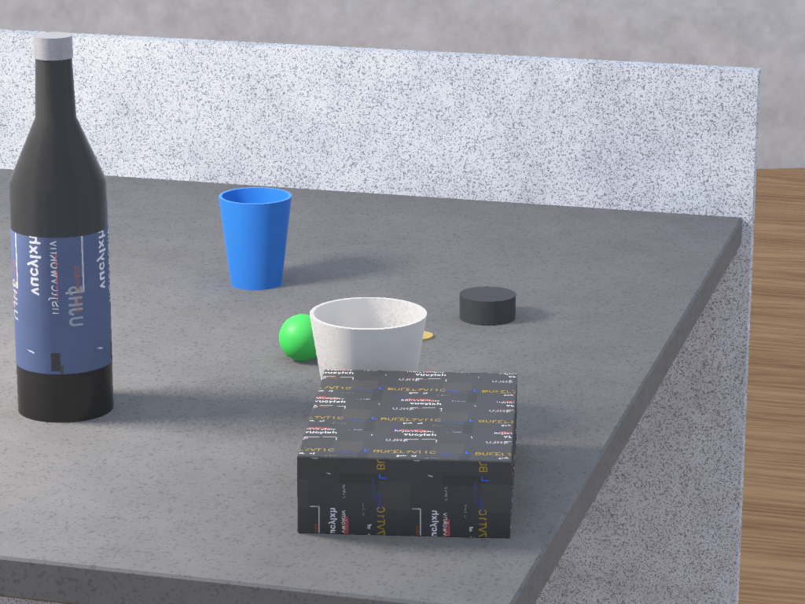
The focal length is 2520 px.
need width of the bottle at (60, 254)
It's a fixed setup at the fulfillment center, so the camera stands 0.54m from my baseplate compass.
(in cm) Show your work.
Depth ≈ 196.1 cm
Edge pixels: (11, 229), (108, 225)
Apparent size = √((108 - 11)² + (229 - 225)²) = 97 px
True size = depth · apparent size / focal length = 196.1 · 97 / 2520 = 7.5 cm
